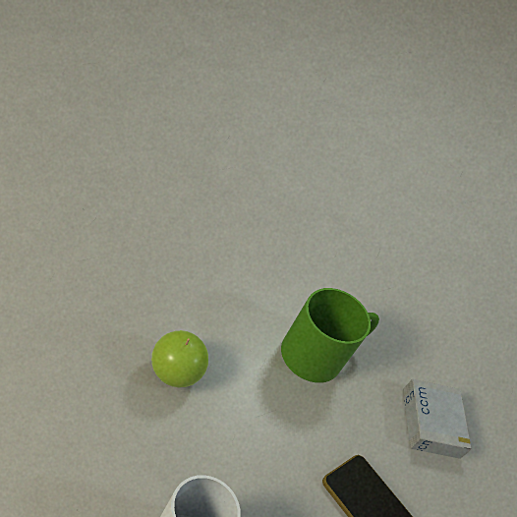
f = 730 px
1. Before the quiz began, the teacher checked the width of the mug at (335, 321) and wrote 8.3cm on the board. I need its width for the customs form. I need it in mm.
83 millimeters
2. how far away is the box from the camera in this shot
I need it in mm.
940 millimeters
